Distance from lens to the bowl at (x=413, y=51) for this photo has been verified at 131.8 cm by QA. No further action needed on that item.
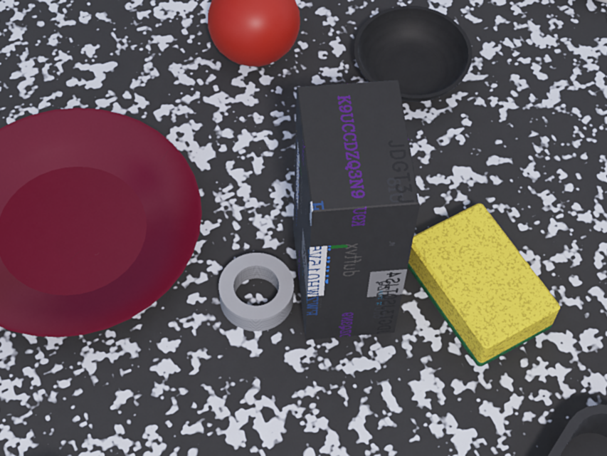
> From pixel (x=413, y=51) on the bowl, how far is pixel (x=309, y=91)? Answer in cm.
35.5 centimetres
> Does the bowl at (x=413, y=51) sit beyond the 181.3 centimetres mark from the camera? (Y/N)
N.
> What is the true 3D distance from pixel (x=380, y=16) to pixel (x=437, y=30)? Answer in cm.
6.8 centimetres
